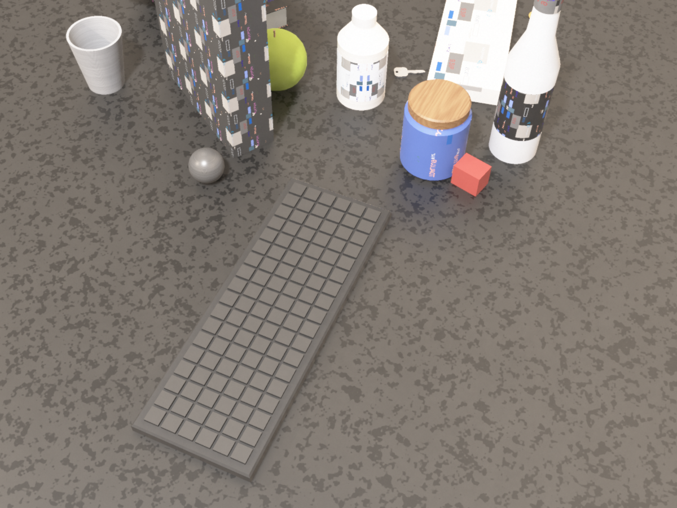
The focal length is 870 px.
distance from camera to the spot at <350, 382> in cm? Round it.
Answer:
89 centimeters.
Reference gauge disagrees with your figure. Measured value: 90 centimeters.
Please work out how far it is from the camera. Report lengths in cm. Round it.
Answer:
90 centimeters.
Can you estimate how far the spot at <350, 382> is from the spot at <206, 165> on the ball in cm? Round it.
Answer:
32 centimeters.
